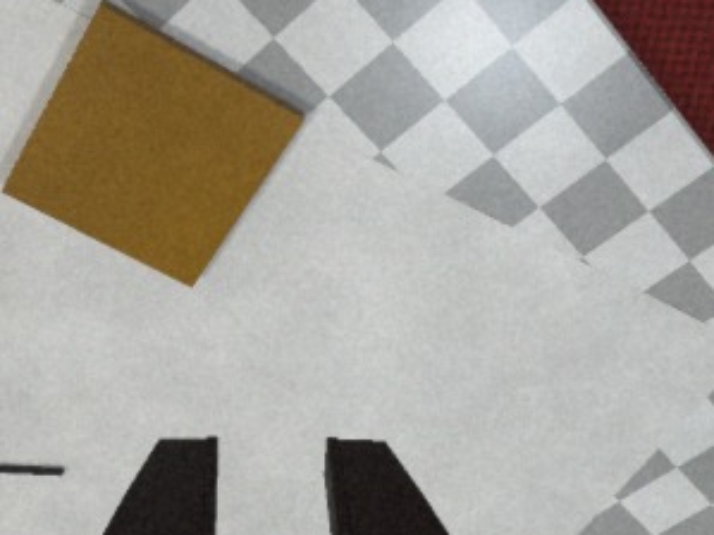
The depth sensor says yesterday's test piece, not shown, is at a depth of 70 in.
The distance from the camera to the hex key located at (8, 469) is 18.5 in.
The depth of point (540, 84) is 15.9 in.
